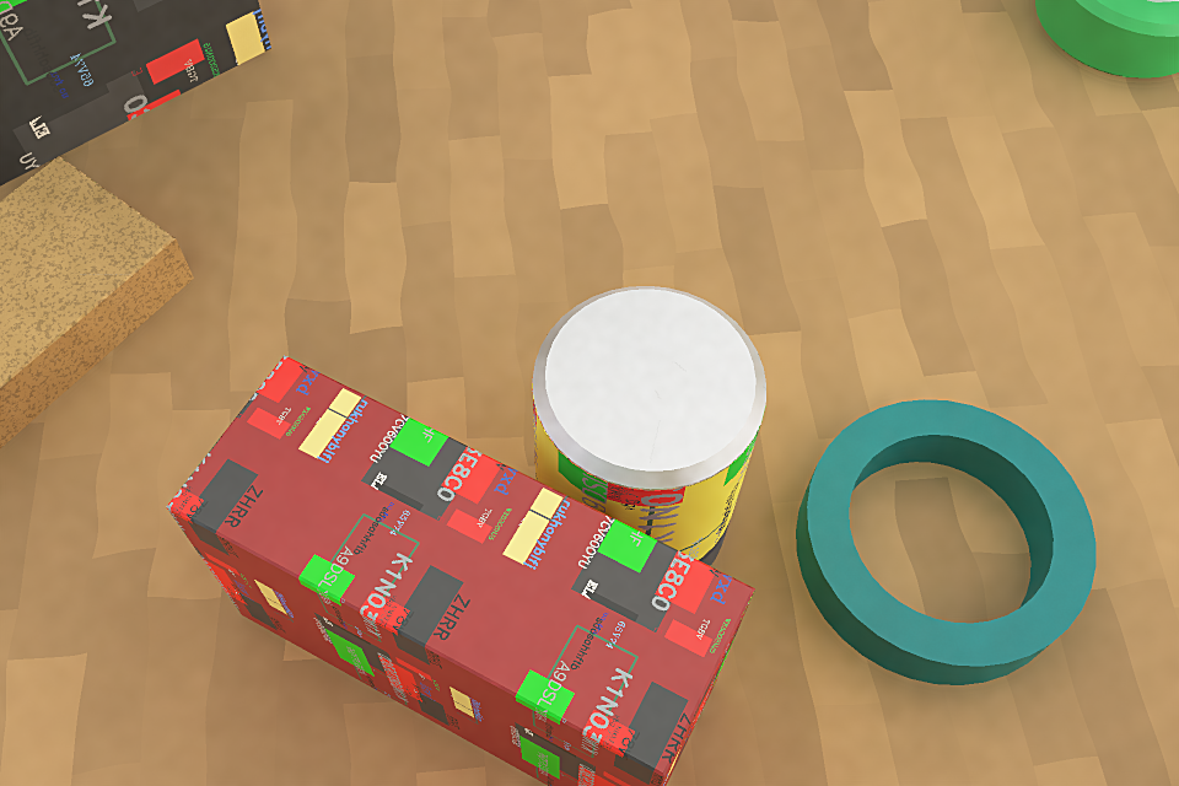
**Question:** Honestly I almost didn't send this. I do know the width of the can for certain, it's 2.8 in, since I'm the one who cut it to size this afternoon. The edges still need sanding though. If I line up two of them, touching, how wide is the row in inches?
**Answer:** 5.6

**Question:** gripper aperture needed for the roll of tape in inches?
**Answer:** 4.1

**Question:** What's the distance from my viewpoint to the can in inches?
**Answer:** 14.2

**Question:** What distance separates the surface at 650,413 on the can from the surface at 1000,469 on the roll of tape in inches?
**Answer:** 6.8

